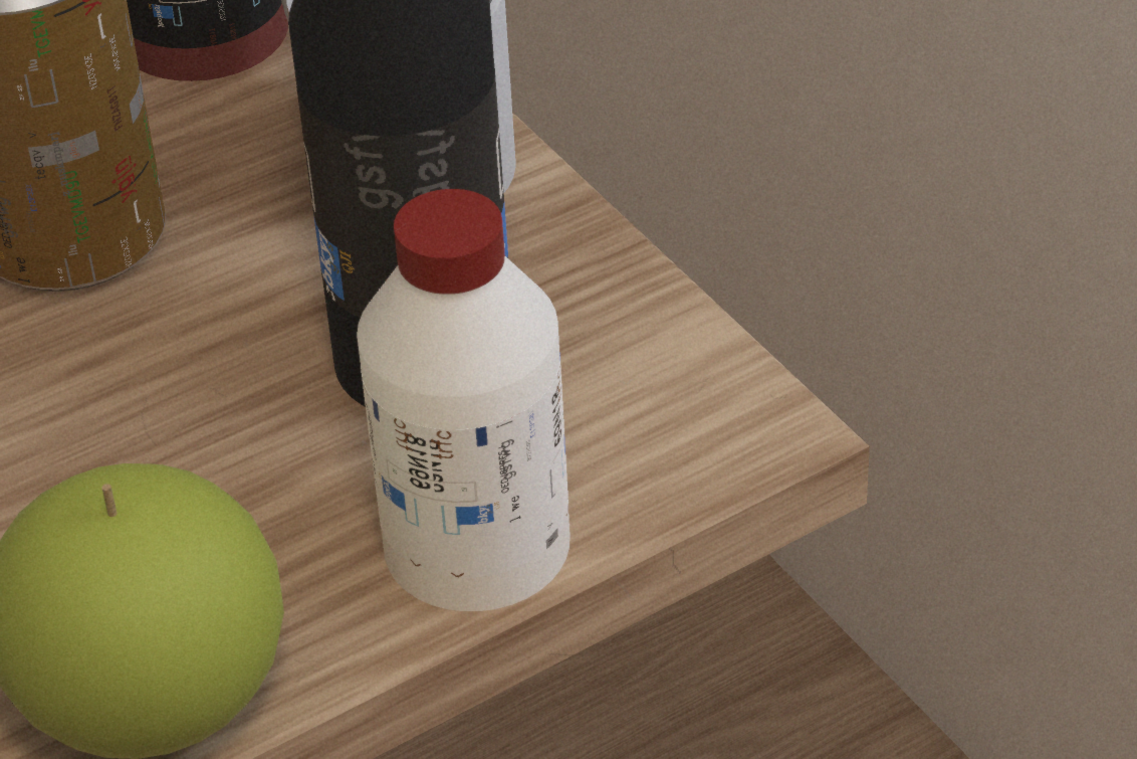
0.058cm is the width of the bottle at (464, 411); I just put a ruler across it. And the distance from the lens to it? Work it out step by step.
0.058cm can't be right, so I'll go by the picture.
Physical span ≈ 5.6 cm
Edge pixels: (366, 411), (562, 388)
Apparent span = sqrt((562 - 366)^2 + (411 - 388)^2) = 197 px
Focal length ≈ 2670 px
Distance = focal length * physical span / apparent span = 2670 * 5.6 / 197 = 75.9 cm
